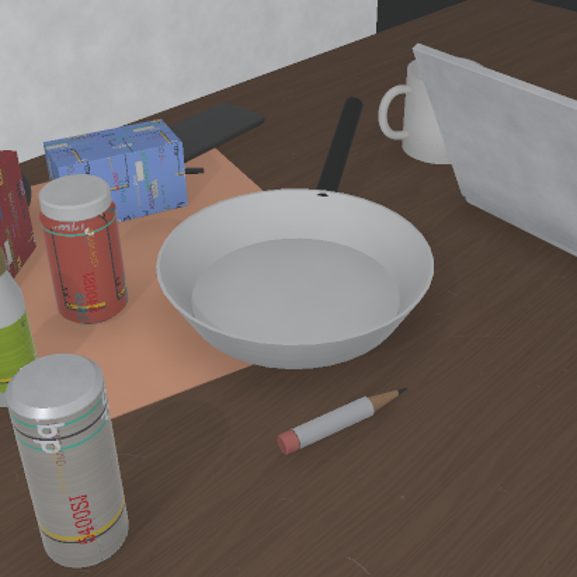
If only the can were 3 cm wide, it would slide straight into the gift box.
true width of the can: 5 cm
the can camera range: 47 cm
